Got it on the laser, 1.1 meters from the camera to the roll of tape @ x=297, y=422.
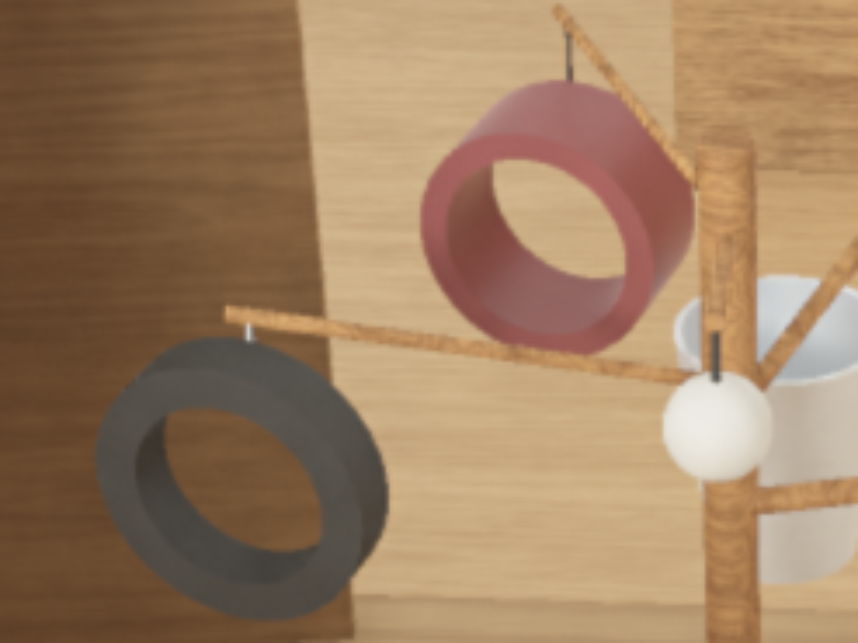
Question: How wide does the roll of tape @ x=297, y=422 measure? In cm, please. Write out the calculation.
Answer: Distance from the camera = 110.0 cm (as stated)
Endpoints: (139, 374), (348, 583)
Size in pixels = √((348 - 139)² + (583 - 374)²) = 296 px
Focal length ≈ 3470 px
Physical size = distance from the camera × size in pixels / focal length = 110.0 × 296 / 3470 = 9.4 cm
